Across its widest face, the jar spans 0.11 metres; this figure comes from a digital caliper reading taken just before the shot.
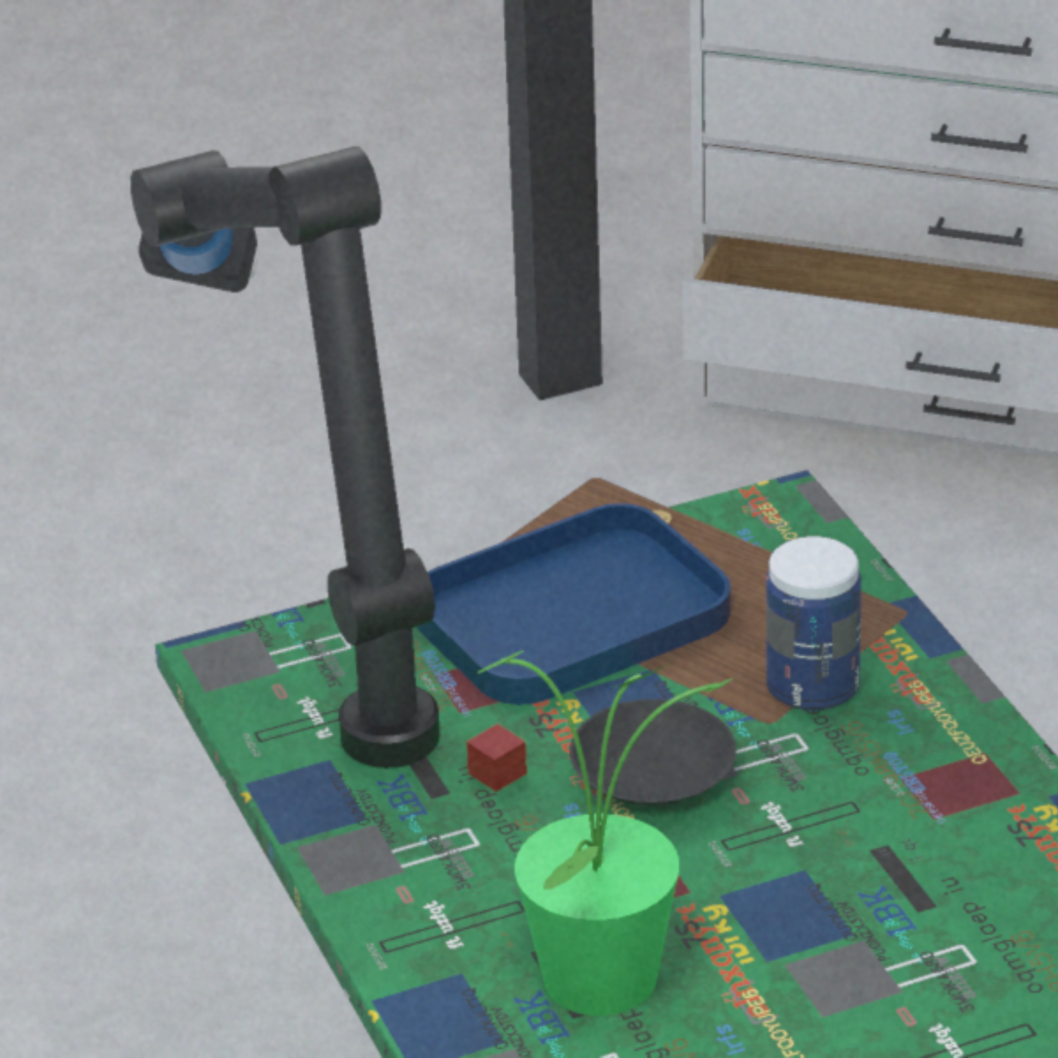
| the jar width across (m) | 0.11 |
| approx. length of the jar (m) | 0.2 |
